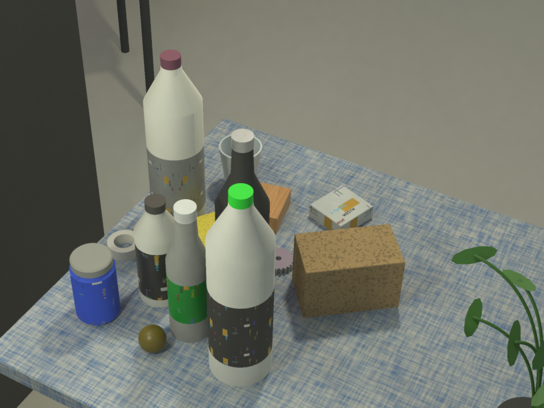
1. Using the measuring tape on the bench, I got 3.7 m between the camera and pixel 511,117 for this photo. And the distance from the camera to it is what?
3.7 m
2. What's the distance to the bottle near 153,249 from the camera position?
1.64 m
